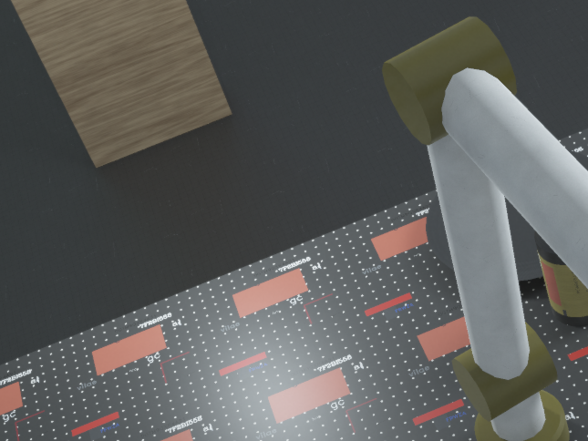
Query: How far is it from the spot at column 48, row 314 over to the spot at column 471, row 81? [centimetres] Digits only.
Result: 218.5
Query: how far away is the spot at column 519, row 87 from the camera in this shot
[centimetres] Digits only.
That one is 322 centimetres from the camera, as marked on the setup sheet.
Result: 322
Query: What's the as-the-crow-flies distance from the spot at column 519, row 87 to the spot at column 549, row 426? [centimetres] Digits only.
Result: 188.8
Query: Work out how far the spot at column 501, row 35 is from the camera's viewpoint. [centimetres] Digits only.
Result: 337.5
